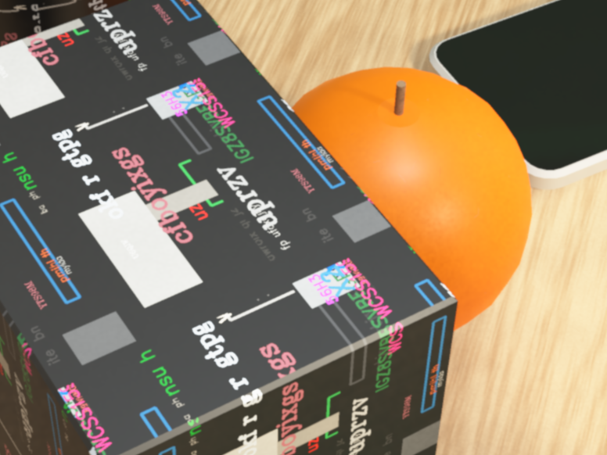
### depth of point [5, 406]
30 cm

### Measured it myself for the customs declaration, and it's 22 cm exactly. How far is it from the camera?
22 cm

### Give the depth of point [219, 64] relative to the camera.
22.8 cm

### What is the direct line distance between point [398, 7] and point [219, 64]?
20.2 cm

